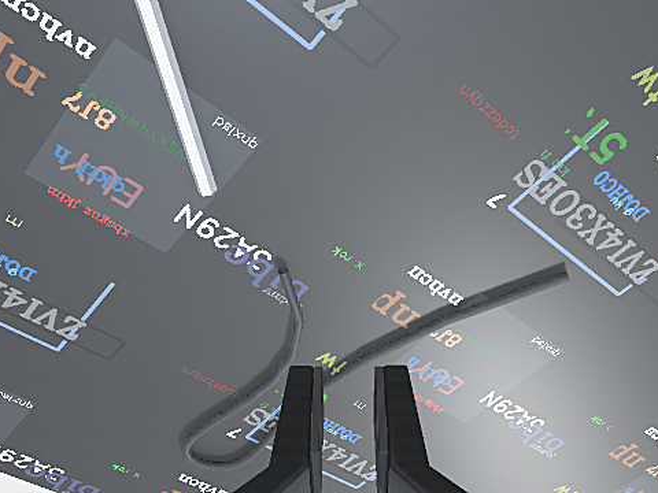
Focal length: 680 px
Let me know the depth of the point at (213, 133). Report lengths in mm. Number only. 220
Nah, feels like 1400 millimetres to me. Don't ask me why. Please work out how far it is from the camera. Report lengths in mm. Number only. 220
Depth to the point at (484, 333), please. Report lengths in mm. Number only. 279
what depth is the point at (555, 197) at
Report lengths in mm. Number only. 241
